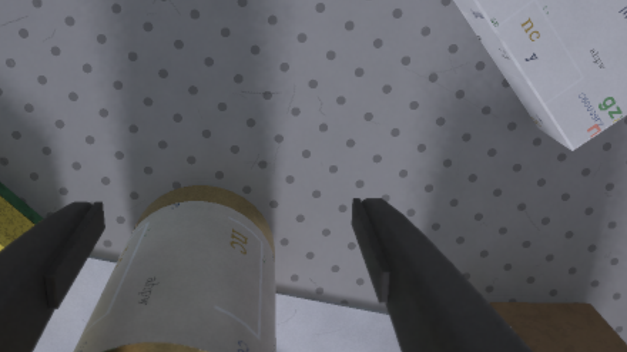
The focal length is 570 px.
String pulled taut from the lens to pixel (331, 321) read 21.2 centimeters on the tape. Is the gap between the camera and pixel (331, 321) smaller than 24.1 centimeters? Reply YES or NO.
YES
